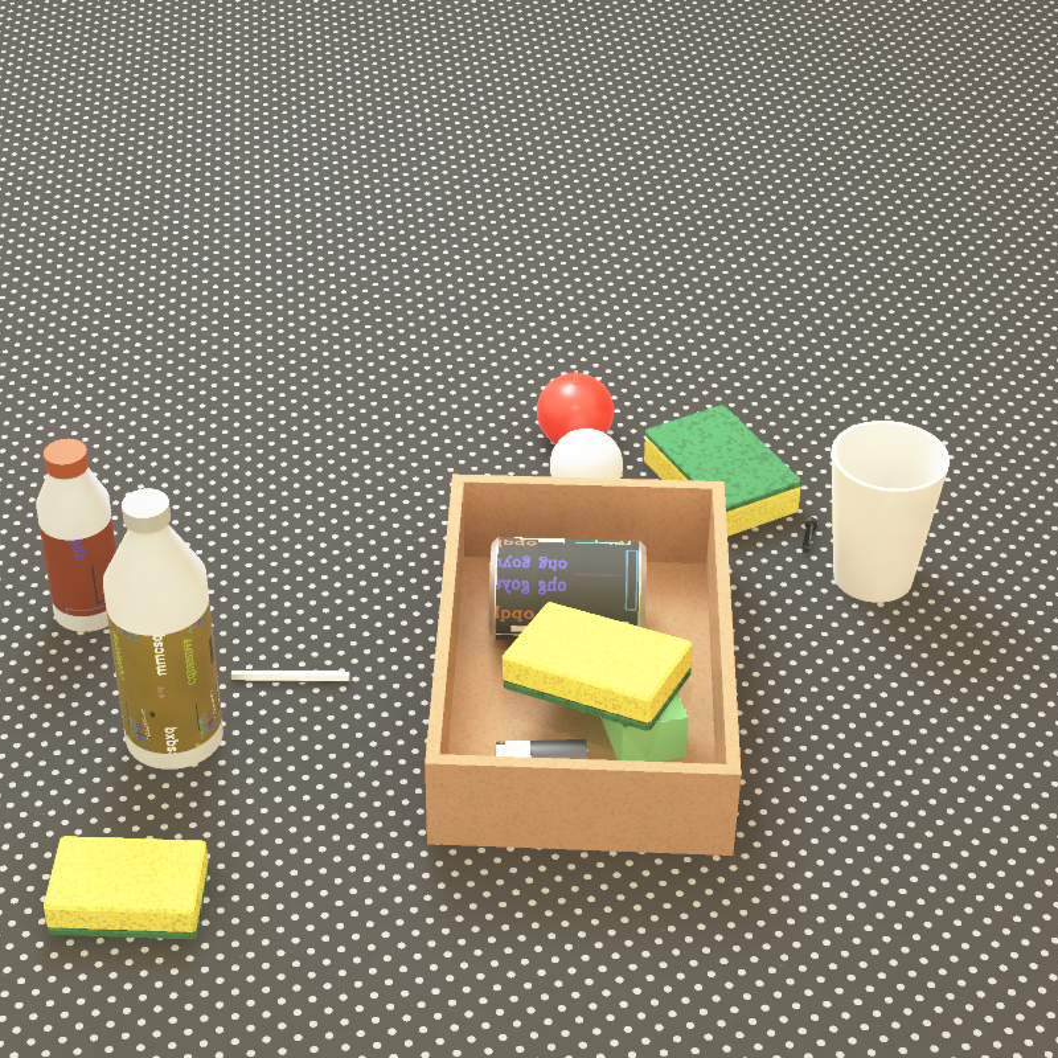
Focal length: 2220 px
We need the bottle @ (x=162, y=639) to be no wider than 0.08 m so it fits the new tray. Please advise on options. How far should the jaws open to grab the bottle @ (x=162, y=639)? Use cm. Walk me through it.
Distance ≈ 145.9 cm
Edge pixels: (110, 636), (211, 621)
Span in the image = √((211 - 110)² + (636 - 621)²) = 102 px
Real span = distance × span in the image / focal length = 145.9 × 102 / 2220 = 6.7 cm
